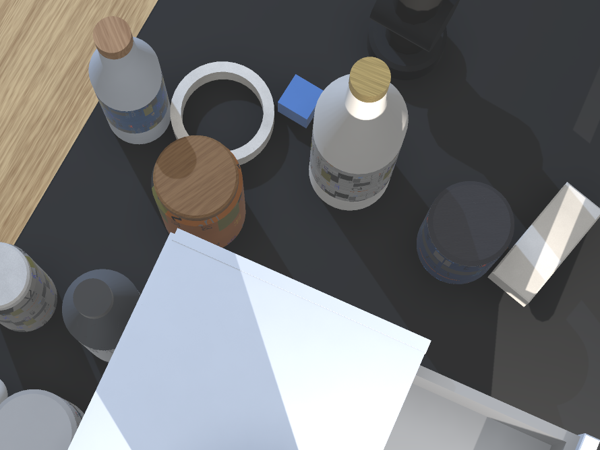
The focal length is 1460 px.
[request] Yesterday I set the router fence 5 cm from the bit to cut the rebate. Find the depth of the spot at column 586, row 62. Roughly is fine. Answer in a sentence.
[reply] The camera sees the spot at column 586, row 62 at a depth of 138 cm.
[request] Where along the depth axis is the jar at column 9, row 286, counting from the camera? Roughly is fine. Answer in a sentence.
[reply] The range from the camera to the jar at column 9, row 286 is 118 cm.
